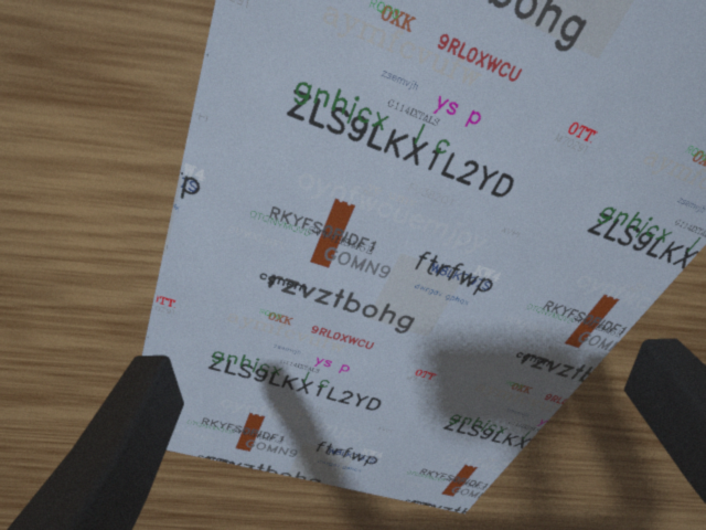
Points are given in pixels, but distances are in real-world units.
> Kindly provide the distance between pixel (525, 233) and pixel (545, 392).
About 69 millimeters.
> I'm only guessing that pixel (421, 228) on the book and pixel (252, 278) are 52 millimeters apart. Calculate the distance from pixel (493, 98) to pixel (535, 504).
About 203 millimeters.
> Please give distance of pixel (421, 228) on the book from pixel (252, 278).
About 53 millimeters.
